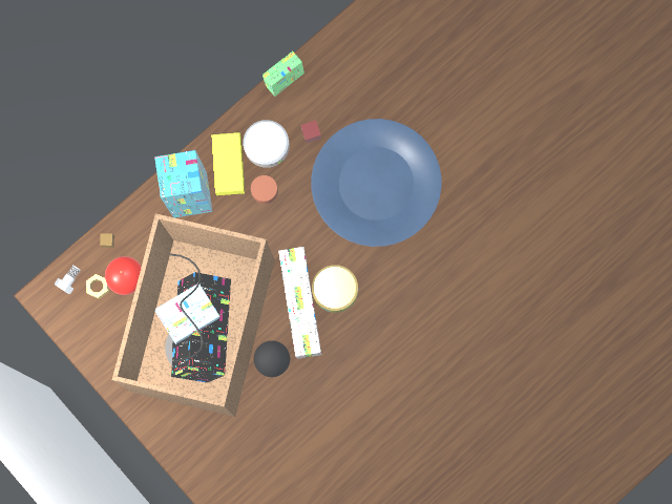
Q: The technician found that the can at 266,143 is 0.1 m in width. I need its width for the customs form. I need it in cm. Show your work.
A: Real size ≈ 10.0 cm (given)
There's nothing to calculate: the width is 10.0 cm.
